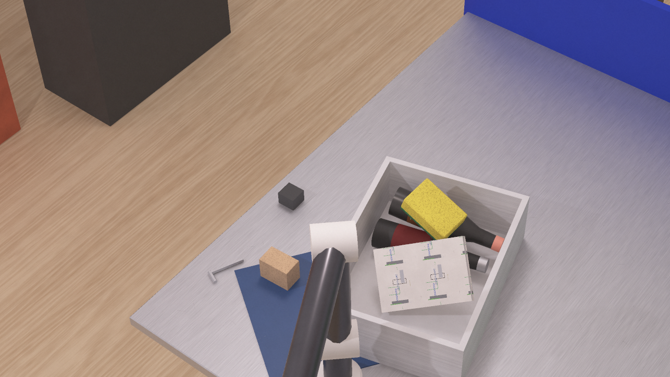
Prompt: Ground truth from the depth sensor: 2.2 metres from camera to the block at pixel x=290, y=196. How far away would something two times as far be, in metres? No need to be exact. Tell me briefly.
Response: It works out to 4.4 metres.

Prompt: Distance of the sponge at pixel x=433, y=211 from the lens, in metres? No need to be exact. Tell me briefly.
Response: The camera is 2 metres from the sponge at pixel x=433, y=211.

